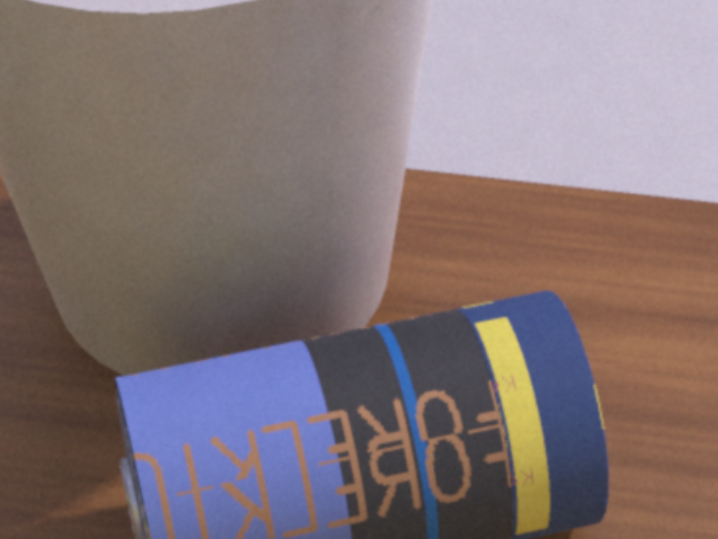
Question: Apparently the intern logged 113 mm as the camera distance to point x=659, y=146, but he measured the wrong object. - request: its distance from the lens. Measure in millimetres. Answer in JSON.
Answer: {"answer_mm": 359}

